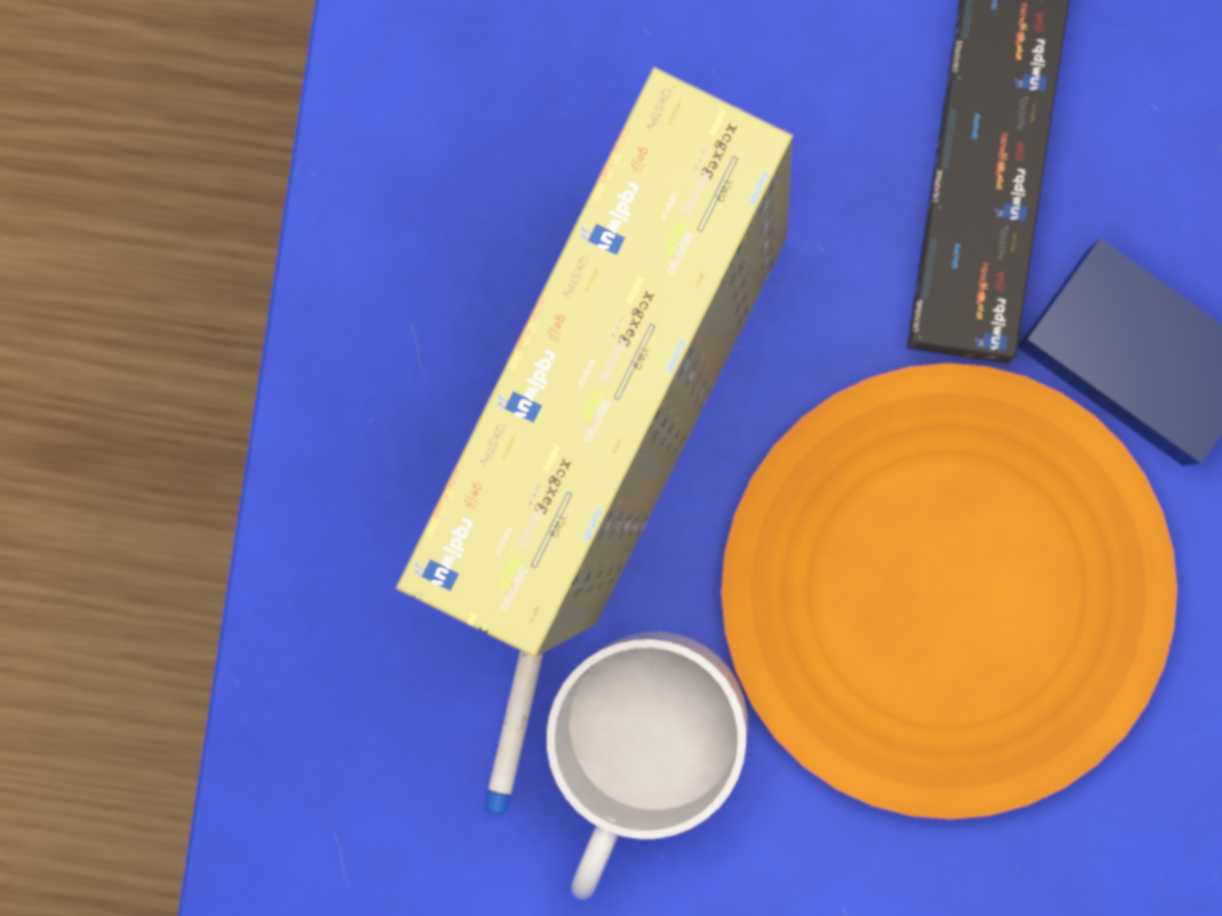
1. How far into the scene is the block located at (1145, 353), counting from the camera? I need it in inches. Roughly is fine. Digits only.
43
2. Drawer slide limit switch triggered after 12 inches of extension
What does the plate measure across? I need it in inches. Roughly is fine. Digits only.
8
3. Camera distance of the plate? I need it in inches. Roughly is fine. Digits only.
45
